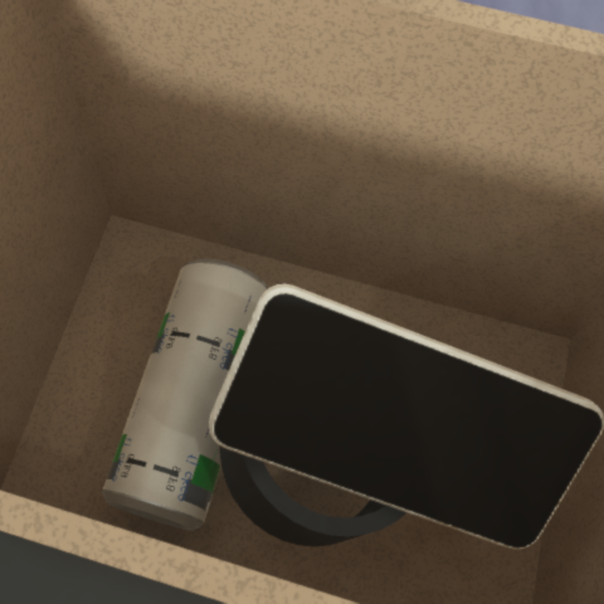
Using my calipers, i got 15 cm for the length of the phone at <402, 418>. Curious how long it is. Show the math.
Physical span ≈ 15.0 cm, as given
So the length is 15.0 cm.
